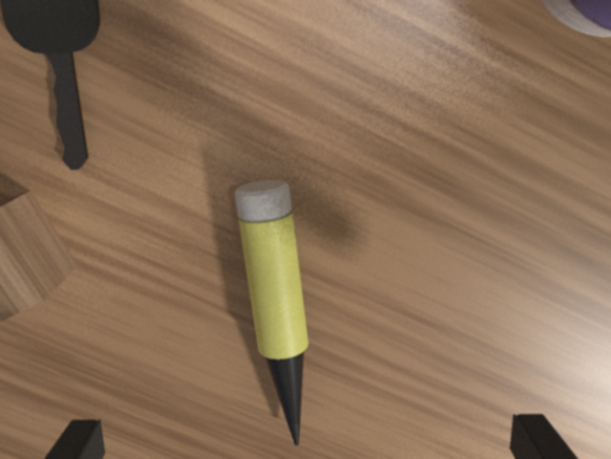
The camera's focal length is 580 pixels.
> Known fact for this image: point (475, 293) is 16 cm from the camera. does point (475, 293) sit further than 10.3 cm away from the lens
Yes.
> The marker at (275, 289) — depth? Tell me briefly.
14.3 cm from the camera.
